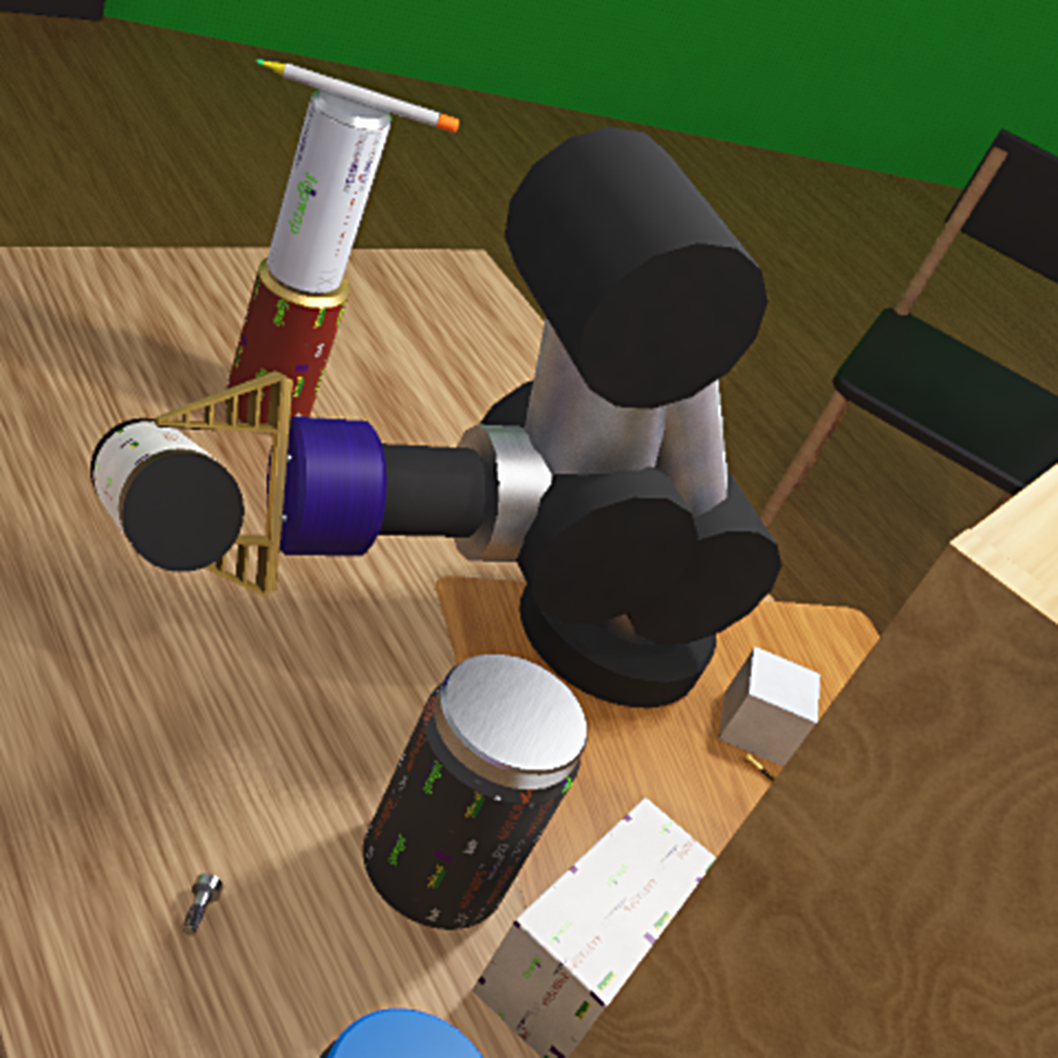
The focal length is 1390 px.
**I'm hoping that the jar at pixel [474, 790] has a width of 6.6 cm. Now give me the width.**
Width-wise, the jar at pixel [474, 790] comes in at 8.1 cm.

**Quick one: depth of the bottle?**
In camera coordinates, the bottle has a depth of 65.9 cm.

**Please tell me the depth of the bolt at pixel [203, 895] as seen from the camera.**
The bolt at pixel [203, 895] is at a depth of 71.4 cm.

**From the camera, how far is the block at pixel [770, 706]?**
Along the camera's viewing axis, the block at pixel [770, 706] is 91.1 cm out.

